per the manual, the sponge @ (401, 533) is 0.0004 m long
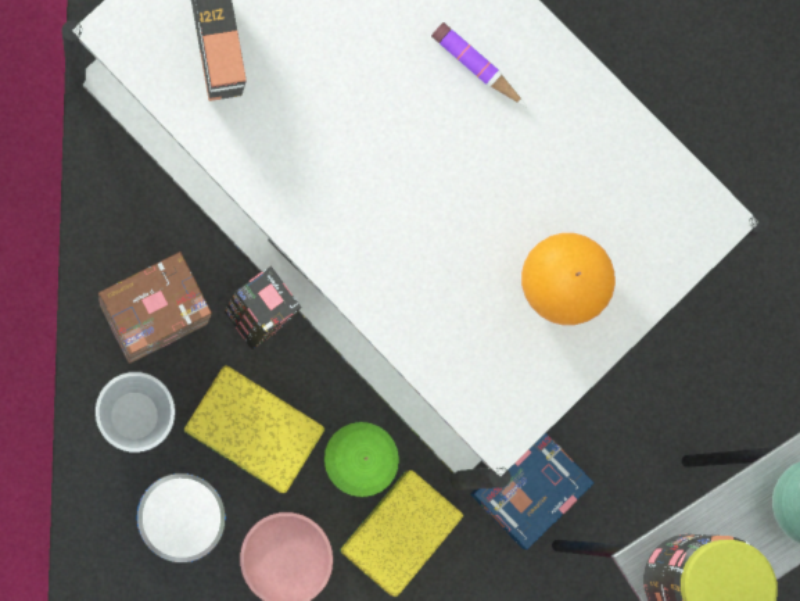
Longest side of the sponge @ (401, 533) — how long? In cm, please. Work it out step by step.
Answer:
0.0004 m can't be right, so I'll go by the picture.
Depth ≈ 190.9 cm
Endpoints: (367, 574), (435, 492)
Size in the image = sqrt((435 - 367)^2 + (574 - 492)^2) = 107 px
Focal length ≈ 2170 px
Physical size = depth * size in the image / focal length = 190.9 * 107 / 2170 = 9.4 cm
